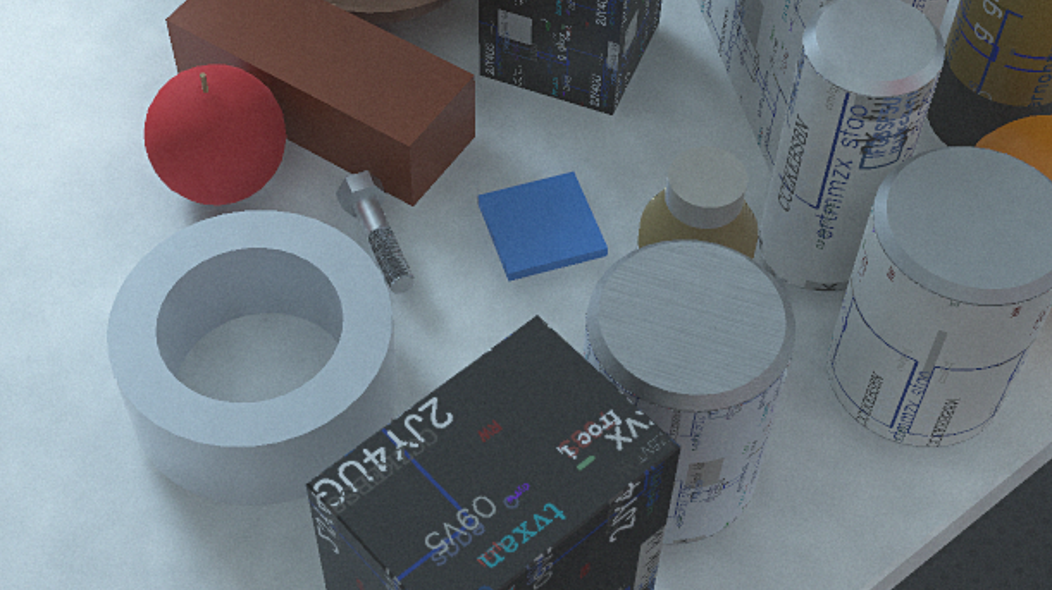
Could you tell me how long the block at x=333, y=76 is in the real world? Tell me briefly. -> Somewhere around 5.9 in.
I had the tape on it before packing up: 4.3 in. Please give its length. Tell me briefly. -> 4.3 in.
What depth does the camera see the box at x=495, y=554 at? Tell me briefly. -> 13.9 in.
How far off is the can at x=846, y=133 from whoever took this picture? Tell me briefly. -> It's 18.2 in away.
